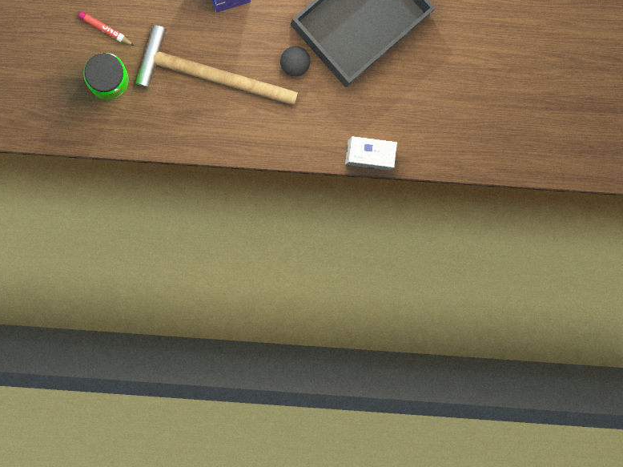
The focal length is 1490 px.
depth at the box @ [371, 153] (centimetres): 260
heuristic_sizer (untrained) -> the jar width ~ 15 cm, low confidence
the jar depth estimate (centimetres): 257
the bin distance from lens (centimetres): 269
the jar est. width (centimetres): 7
